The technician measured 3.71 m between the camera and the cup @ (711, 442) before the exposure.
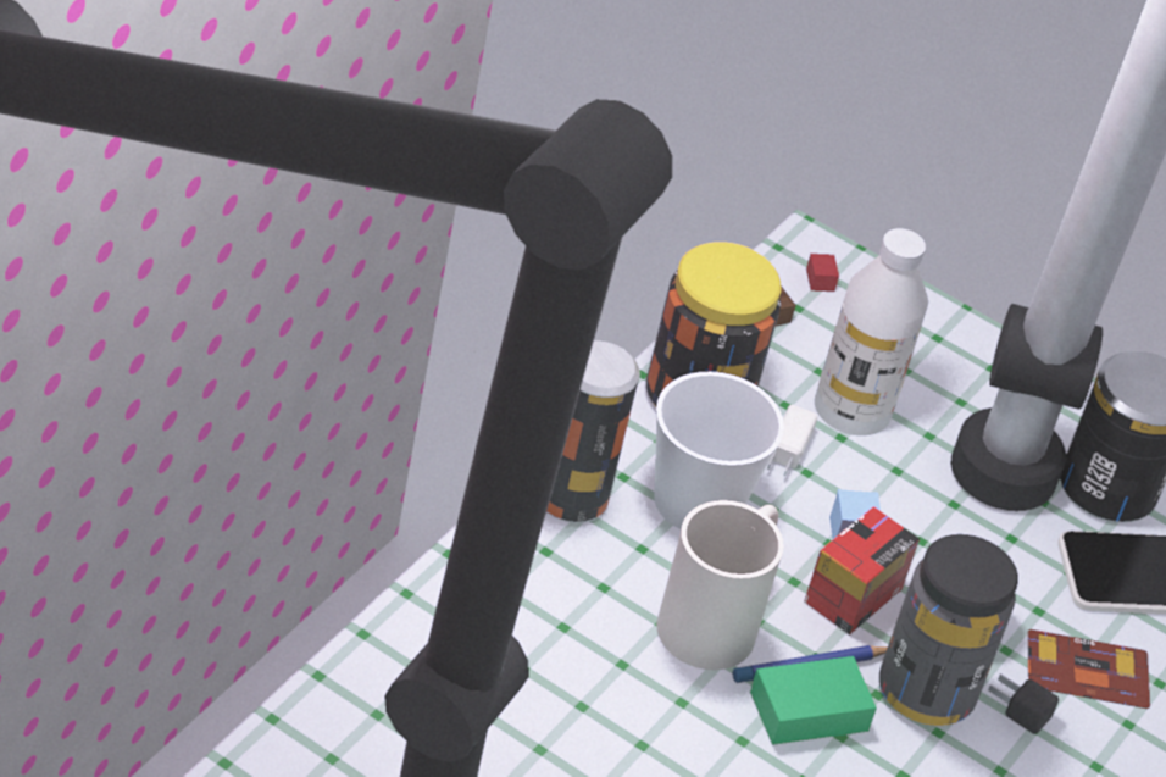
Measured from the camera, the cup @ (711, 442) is 3.71 m away.
